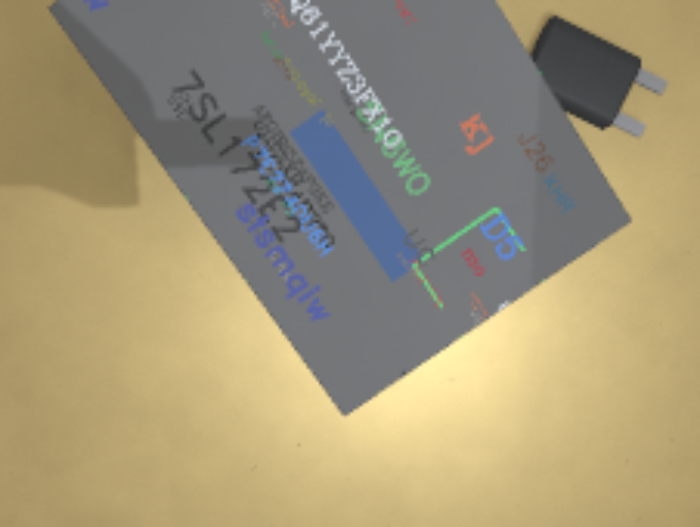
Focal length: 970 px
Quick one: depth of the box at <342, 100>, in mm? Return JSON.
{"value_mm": 399}
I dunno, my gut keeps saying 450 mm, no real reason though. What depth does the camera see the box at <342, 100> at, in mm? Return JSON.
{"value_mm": 399}
